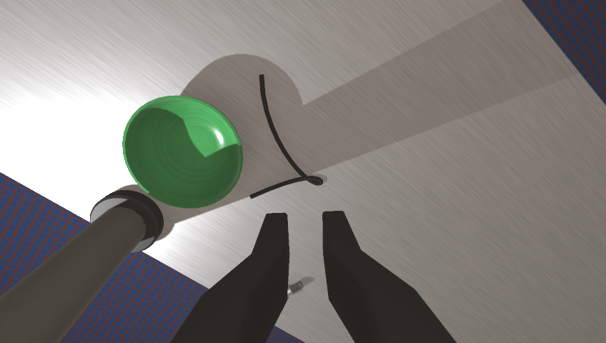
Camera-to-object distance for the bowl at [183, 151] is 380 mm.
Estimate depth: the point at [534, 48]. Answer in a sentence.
The range from the camera to the point at [534, 48] is 362 mm.

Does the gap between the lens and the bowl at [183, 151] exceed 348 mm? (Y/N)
Y

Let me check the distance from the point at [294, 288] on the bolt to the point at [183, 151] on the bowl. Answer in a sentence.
Between the point at [294, 288] on the bolt and the point at [183, 151] on the bowl, the distance is 264 mm.

